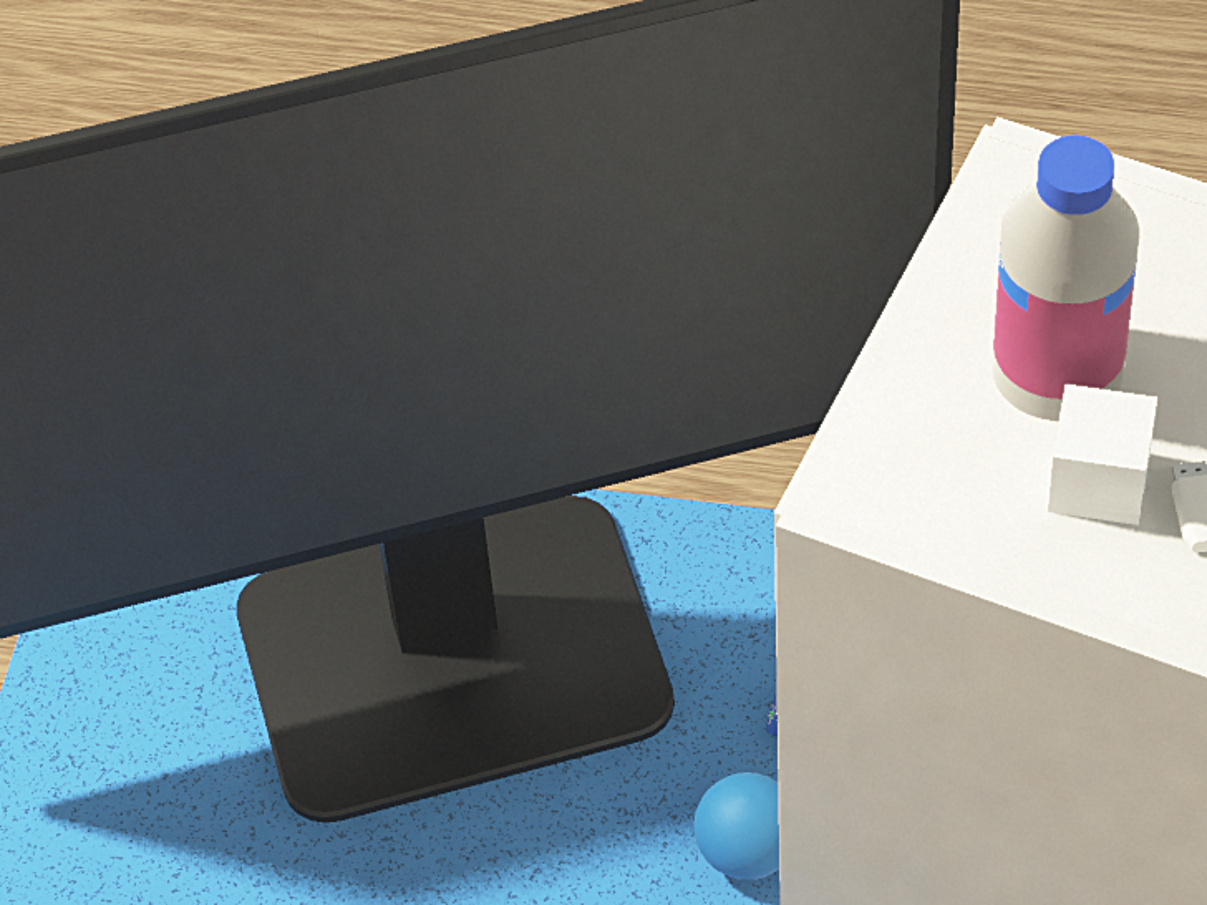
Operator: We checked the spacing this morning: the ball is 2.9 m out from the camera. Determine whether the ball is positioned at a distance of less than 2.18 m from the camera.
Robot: Nope
